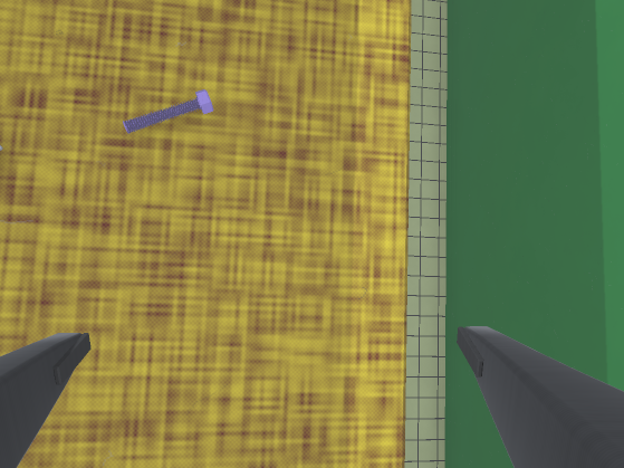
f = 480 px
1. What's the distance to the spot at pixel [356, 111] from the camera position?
23 cm
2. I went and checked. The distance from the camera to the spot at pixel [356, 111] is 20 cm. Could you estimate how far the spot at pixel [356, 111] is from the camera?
20 cm
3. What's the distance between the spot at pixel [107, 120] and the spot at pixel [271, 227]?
7.5 cm
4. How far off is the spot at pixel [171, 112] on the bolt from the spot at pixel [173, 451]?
12.6 cm
